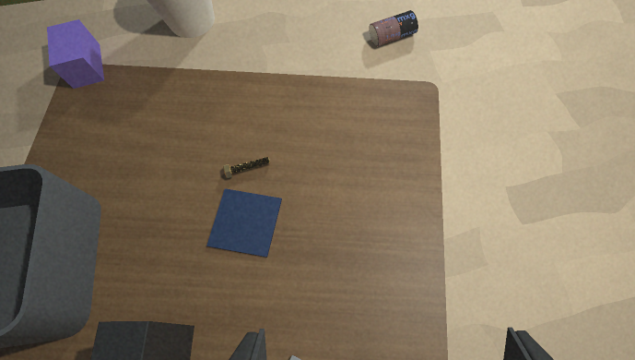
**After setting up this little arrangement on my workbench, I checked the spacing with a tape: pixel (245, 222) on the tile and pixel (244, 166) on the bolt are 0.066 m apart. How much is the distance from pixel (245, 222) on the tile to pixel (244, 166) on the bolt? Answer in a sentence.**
The stated value is 0.066 m.

